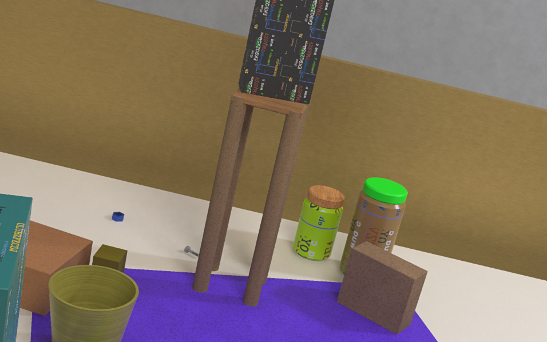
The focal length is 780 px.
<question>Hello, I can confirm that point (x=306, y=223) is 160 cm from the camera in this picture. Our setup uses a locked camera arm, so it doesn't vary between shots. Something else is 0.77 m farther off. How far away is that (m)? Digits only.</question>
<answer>2.37</answer>
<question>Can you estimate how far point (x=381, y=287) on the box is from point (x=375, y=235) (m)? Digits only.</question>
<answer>0.141</answer>
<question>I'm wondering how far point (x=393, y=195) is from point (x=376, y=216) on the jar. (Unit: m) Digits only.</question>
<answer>0.054</answer>
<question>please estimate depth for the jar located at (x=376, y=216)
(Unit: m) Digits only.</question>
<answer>1.516</answer>
